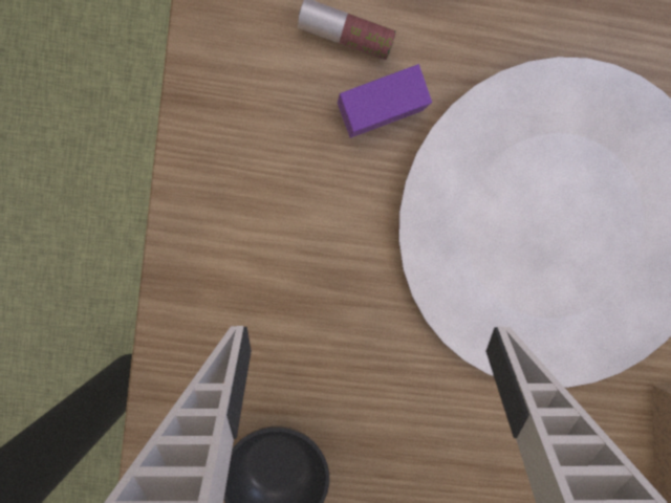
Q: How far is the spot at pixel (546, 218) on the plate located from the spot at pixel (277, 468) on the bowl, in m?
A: approx. 0.297 m
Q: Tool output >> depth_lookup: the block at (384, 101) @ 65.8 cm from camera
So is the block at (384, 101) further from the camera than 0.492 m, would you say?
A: yes
